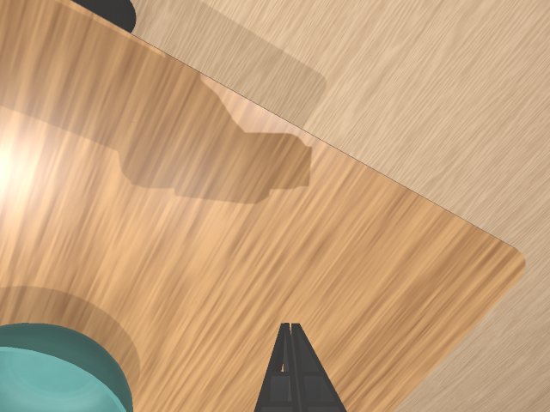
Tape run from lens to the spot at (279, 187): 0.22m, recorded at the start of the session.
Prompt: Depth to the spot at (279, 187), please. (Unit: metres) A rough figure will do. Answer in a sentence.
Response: You said it's 0.22m.

